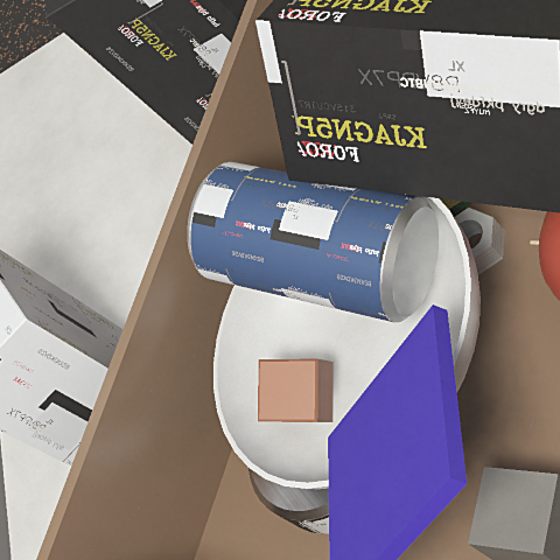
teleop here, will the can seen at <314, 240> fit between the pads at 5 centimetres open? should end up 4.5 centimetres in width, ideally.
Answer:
No.
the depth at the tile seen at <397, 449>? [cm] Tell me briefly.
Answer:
About 61.3 centimetres.
